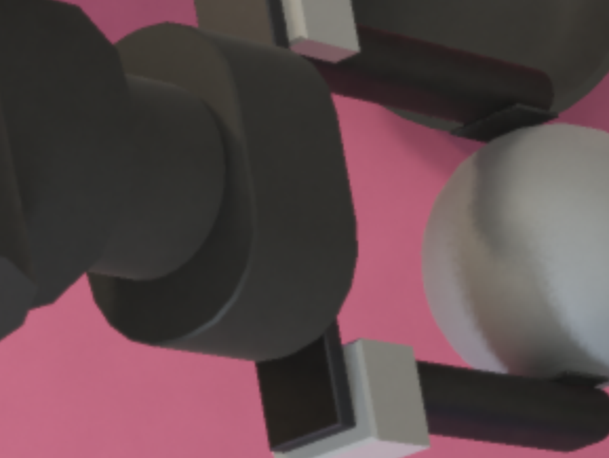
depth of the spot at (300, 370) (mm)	911
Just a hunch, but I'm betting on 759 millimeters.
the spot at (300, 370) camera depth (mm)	911
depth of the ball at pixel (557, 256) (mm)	976
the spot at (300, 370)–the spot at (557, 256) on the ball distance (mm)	92
